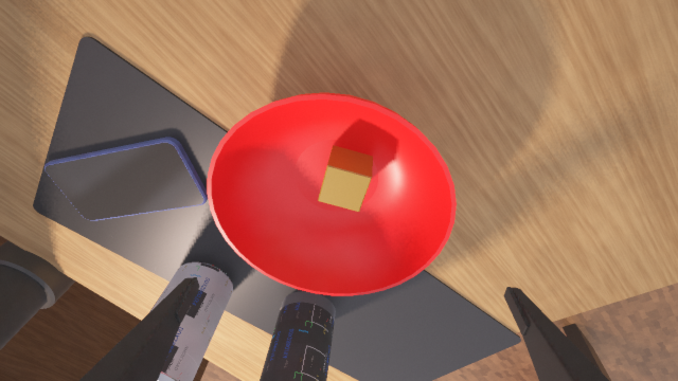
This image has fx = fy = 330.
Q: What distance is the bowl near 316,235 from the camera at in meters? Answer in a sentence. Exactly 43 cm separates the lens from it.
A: Seen from the camera, the bowl near 316,235 lies at a depth of 0.43 m.
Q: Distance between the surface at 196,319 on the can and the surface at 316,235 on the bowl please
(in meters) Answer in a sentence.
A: Measured in 3D, the distance from the surface at 196,319 on the can to the surface at 316,235 on the bowl is 0.195 m.
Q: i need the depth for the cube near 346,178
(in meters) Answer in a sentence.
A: The cube near 346,178 is at a depth of 0.337 m.
